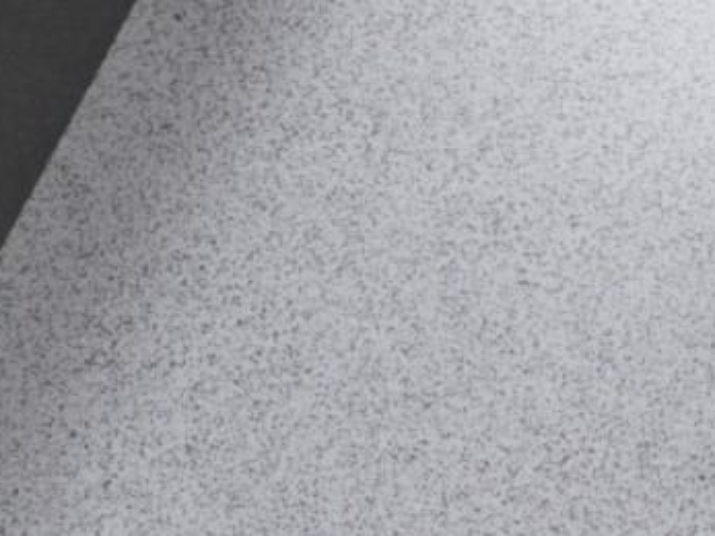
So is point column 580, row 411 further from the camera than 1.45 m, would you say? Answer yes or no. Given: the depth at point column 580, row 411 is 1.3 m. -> No.
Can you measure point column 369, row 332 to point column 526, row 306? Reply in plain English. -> The Euclidean distance from point column 369, row 332 to point column 526, row 306 measures 0.05 m.
